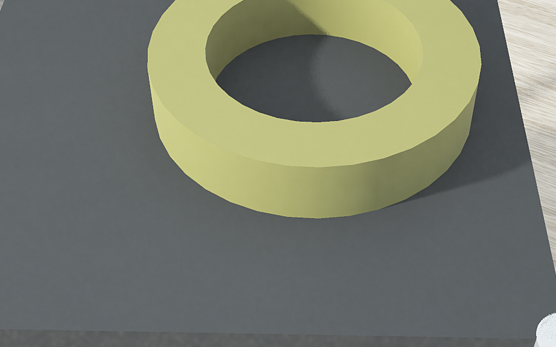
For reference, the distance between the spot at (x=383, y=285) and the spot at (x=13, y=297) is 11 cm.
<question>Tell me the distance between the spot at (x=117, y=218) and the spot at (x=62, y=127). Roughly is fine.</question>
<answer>The segment joining the spot at (x=117, y=218) and the spot at (x=62, y=127) has a length of 5 cm.</answer>
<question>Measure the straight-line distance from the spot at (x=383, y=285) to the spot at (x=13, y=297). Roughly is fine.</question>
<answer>Measured point to point, the spot at (x=383, y=285) and the spot at (x=13, y=297) are 11 cm apart.</answer>
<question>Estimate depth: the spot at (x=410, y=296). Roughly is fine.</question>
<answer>In camera coordinates, the spot at (x=410, y=296) has a depth of 28 cm.</answer>
